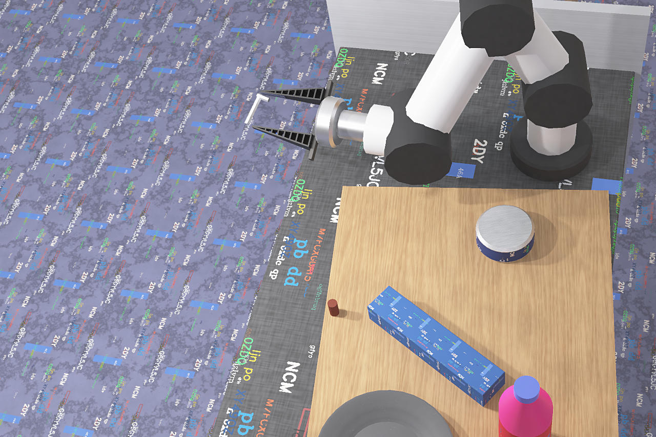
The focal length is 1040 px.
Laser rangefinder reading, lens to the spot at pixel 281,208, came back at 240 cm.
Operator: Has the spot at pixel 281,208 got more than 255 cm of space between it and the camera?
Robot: nope
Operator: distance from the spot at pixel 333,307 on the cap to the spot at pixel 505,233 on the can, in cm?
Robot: I get 27 cm.
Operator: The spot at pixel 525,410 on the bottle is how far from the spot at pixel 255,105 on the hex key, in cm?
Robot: I get 63 cm.
